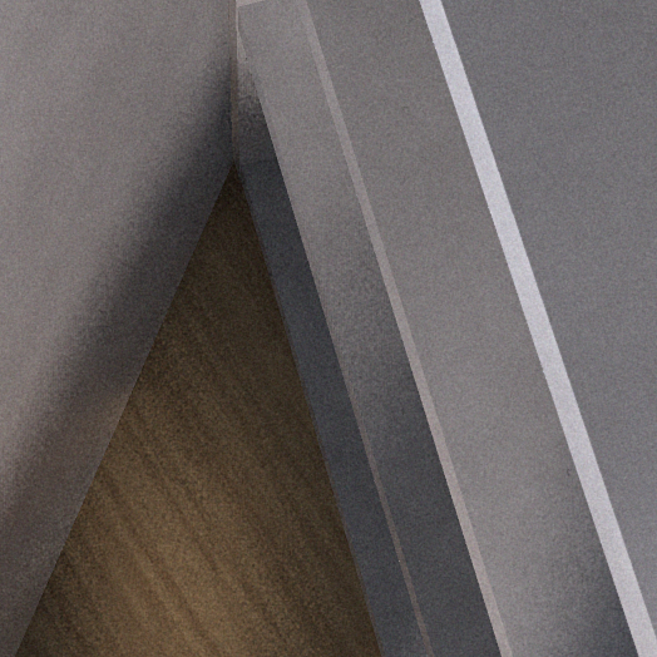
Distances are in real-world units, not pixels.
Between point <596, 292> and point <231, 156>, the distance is 50.1 centimetres.
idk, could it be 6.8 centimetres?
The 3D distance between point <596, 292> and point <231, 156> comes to 50.1 centimetres.
